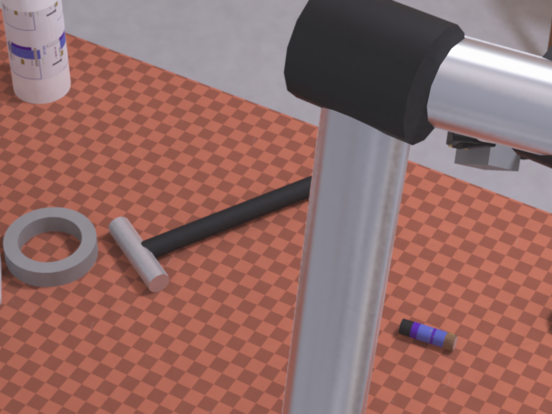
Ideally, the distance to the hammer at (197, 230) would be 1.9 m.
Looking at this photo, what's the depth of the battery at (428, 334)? around 1.81 m
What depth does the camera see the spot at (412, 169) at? around 2.03 m
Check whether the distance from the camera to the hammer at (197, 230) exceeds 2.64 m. no
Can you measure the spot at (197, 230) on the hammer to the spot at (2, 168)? around 0.29 m
